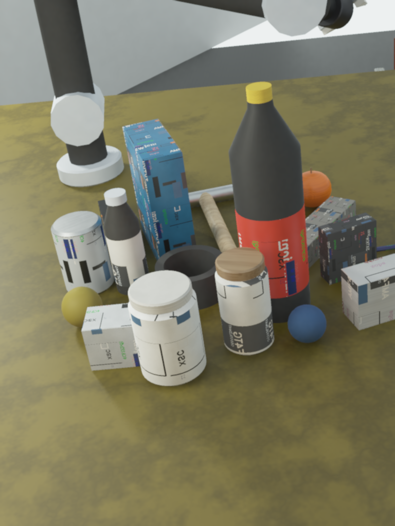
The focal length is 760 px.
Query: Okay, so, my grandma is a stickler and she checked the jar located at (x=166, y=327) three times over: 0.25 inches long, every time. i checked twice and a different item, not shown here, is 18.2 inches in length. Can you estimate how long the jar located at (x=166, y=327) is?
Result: 0.25 inches can't be right. It looks like about 5.5 inches.
